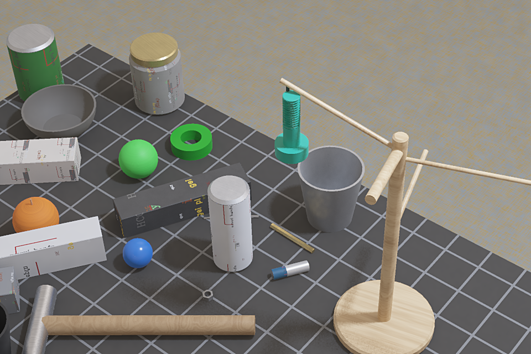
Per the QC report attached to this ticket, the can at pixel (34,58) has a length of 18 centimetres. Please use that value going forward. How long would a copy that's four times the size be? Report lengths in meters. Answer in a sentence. That comes to 0.72 m.
